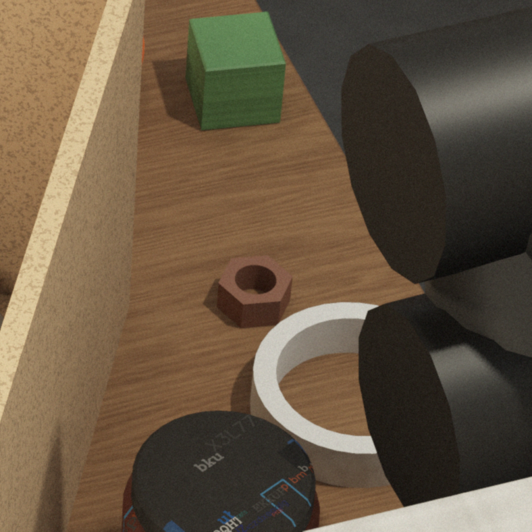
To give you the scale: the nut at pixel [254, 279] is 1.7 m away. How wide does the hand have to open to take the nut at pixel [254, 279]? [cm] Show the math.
Depth ~ 170.0 cm (as stated)
Endpoints: (218, 288), (290, 294)
Span in the image = sqrt((290 - 218)**2 + (294 - 288)**2) = 72 px
Focal length ~ 2770 px
Physical span = depth * span in the image / focal length = 170.0 * 72 / 2770 = 4.4 cm
